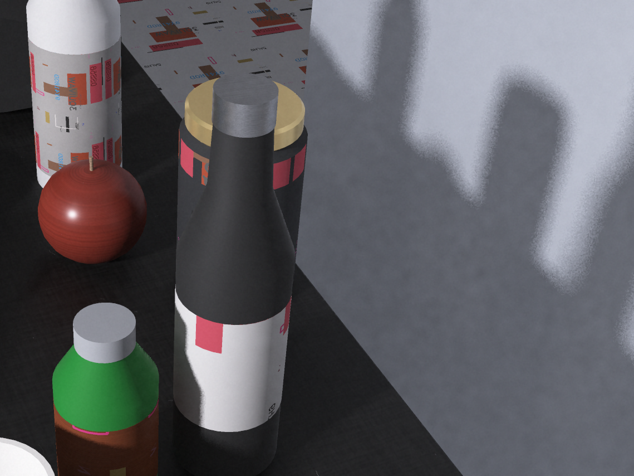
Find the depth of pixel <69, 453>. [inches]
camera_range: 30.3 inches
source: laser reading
The stated value is 30.3 inches.
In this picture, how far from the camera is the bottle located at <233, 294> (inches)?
29.1 inches.
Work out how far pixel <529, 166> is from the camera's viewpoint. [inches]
55.3 inches from the camera.
